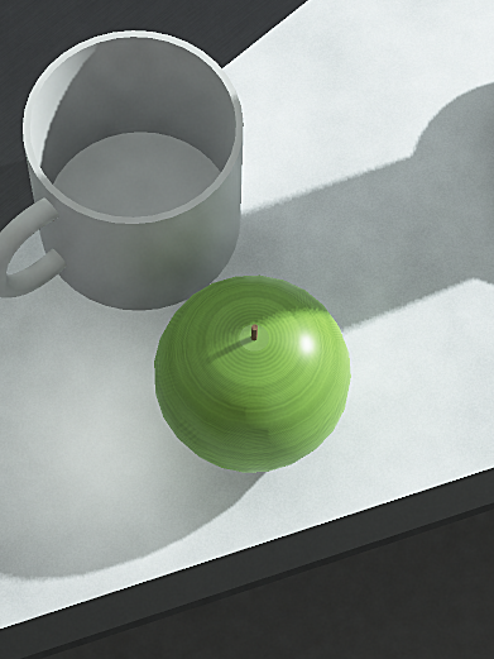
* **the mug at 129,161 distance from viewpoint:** 870mm
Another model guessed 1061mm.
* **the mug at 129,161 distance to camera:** 870mm
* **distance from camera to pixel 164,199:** 862mm
